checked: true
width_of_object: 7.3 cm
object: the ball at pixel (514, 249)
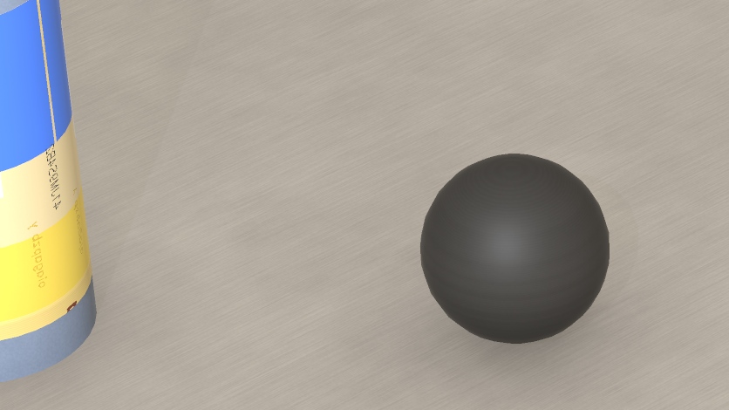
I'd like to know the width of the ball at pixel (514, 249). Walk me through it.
Physical size ≈ 7.3 cm (given)
Answer: 7.3 cm
